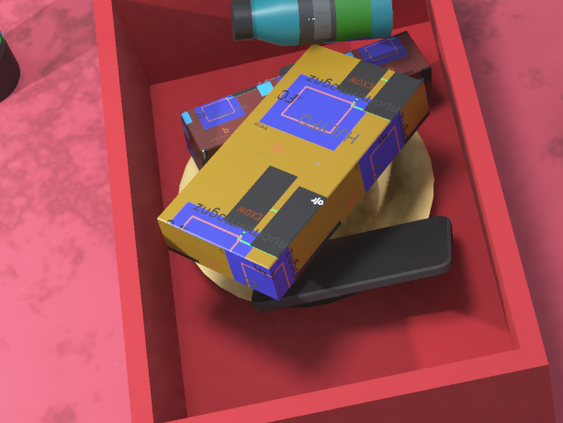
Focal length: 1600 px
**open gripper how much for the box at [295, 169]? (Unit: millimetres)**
about 102 millimeters

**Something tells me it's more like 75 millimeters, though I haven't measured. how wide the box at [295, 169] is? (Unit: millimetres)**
about 102 millimeters

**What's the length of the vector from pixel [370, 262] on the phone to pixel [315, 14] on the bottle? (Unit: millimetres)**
about 181 millimeters

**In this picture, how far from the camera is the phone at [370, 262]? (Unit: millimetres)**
about 1116 millimeters

